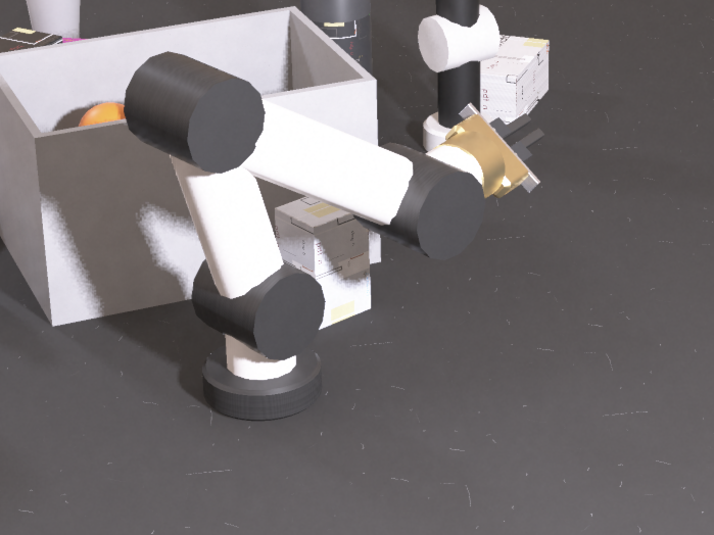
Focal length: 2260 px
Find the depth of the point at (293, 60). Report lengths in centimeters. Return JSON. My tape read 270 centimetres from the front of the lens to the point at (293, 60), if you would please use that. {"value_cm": 270}
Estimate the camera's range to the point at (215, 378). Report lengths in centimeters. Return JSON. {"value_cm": 226}
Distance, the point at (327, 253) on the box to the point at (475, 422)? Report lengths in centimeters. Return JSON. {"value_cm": 27}
